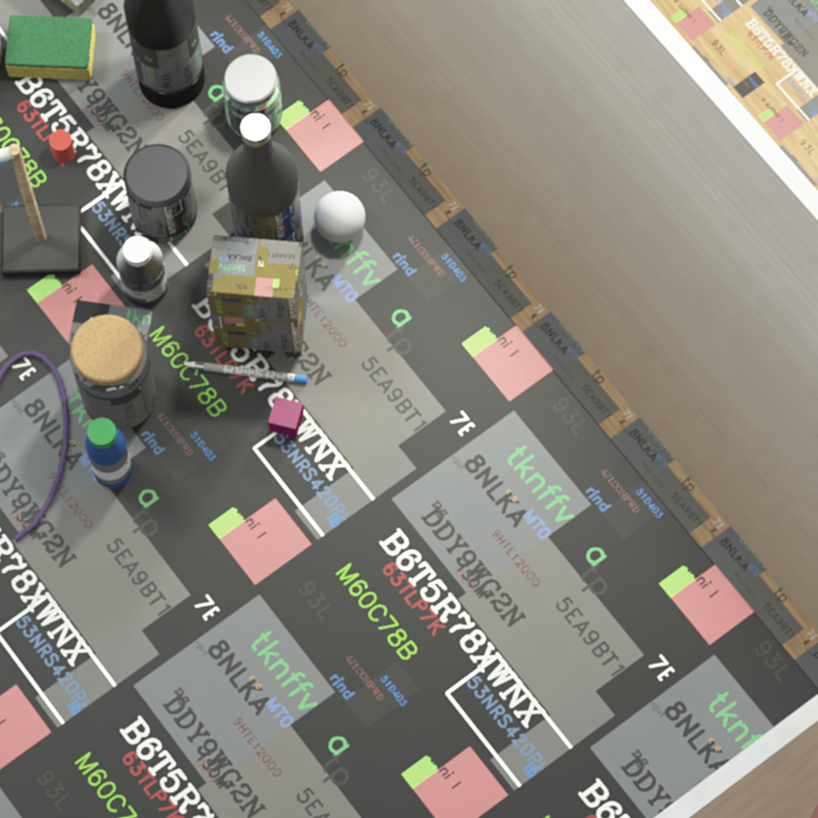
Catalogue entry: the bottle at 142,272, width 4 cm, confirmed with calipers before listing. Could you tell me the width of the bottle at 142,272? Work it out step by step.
True span: about 4.0 cm (given)
There's nothing to calculate: the width is 4.0 cm.
